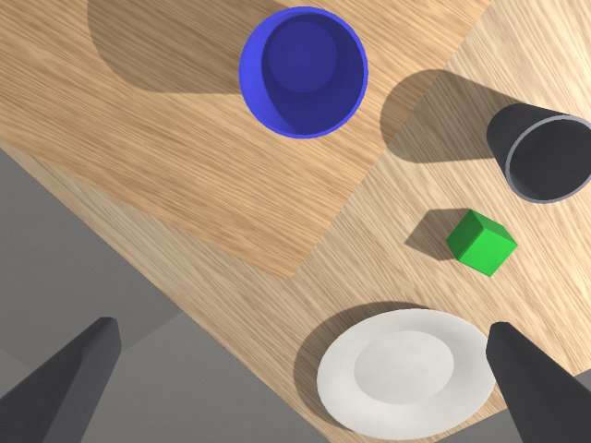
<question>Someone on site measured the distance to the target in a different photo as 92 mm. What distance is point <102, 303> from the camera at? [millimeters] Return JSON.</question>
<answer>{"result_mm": 1662}</answer>
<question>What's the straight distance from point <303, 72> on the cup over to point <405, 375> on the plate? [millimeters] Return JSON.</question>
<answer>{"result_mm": 365}</answer>
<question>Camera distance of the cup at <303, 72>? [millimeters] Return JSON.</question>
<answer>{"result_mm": 408}</answer>
